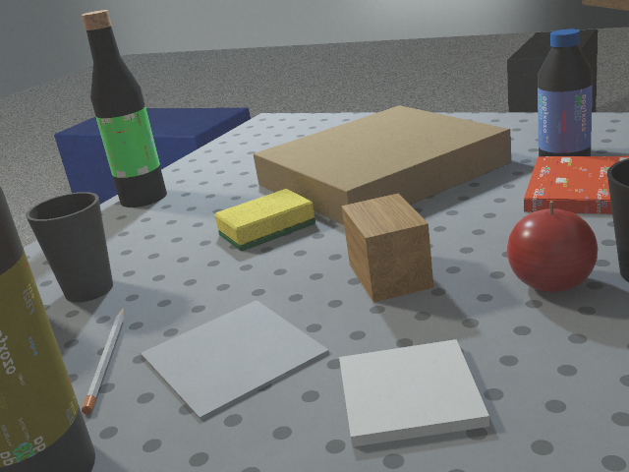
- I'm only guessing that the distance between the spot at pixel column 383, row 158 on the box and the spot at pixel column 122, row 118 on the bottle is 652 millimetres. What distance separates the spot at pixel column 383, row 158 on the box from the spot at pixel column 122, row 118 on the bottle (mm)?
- 312 millimetres
